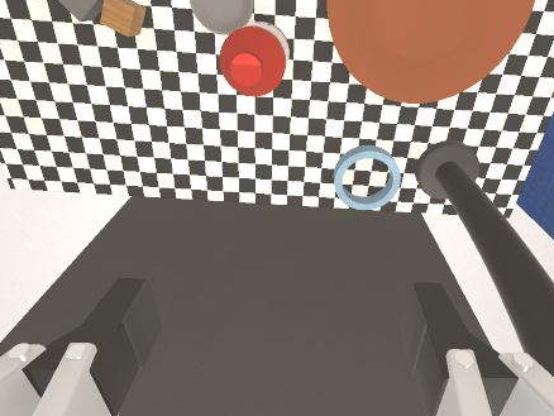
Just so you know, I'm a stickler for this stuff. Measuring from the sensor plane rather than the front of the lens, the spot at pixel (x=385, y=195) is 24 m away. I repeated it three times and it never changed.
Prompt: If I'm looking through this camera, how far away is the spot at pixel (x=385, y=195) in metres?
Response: It looks closer to 0.528 m, so I'd double-check that 24 m.

